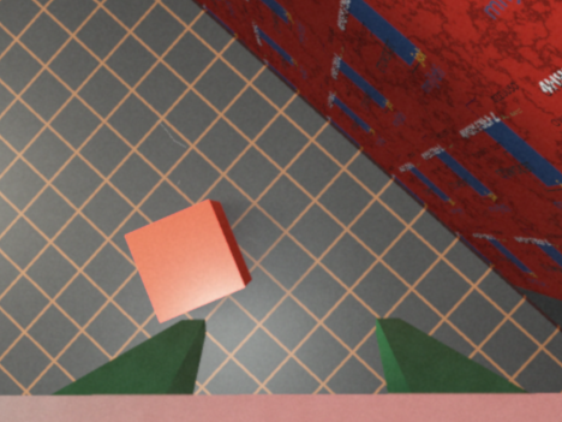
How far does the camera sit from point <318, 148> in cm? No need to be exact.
23

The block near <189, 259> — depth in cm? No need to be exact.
21

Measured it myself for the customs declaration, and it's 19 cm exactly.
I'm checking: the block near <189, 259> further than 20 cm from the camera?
no

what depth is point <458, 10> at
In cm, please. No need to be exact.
30

